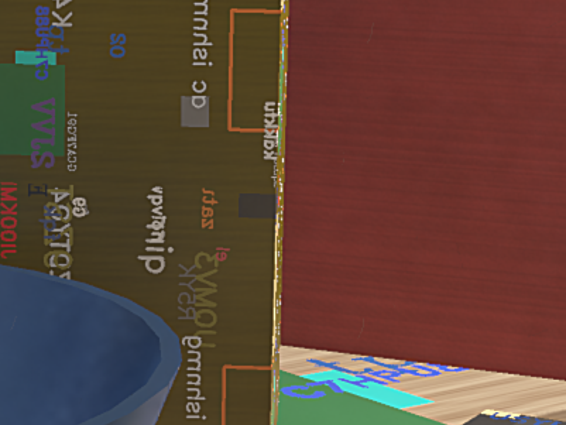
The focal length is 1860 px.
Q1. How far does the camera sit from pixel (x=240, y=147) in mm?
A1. 356 millimeters.

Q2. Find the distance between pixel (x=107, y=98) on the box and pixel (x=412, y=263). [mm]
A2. 151 millimeters.

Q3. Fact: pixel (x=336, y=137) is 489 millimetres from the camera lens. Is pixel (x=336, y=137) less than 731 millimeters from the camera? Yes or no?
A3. Yes.

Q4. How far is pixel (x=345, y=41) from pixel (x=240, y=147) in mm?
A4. 135 millimeters.

